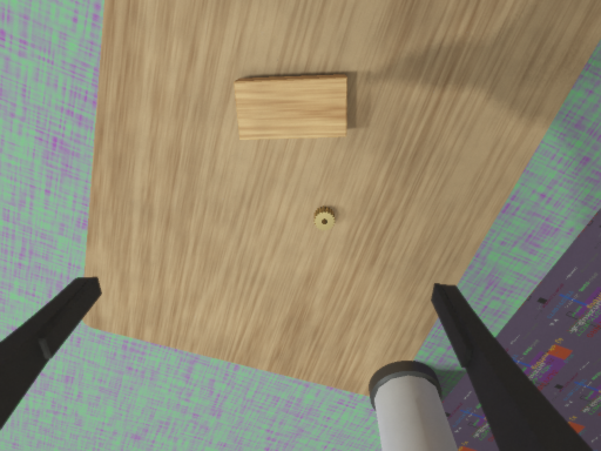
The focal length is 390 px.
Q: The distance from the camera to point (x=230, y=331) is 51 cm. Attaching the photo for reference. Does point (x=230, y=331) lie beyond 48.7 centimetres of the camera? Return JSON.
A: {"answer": true}
